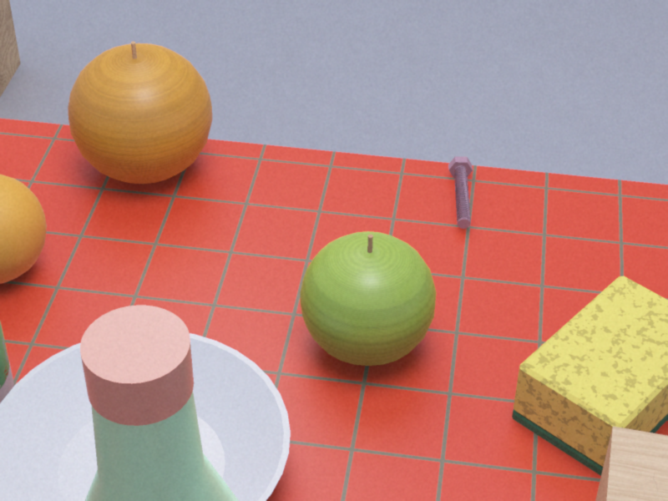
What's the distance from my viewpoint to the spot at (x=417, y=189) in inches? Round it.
31
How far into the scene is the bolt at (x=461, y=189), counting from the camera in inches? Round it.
30
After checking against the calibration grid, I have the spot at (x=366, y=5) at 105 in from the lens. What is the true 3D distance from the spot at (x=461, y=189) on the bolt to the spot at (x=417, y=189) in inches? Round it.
1
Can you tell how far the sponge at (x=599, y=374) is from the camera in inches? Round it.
24
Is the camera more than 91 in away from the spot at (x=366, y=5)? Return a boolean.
true
